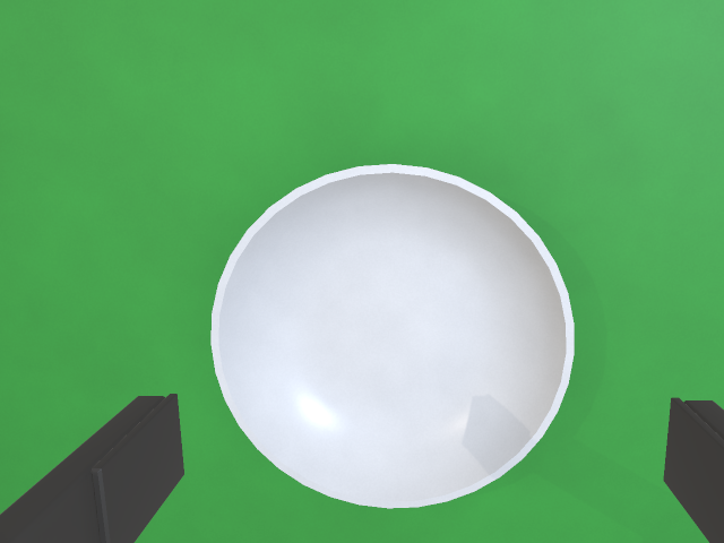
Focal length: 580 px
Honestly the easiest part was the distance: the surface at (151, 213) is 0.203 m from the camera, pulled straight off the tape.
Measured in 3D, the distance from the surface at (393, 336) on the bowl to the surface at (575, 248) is 0.069 m.
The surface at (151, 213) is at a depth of 0.203 m.
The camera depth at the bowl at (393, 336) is 0.201 m.
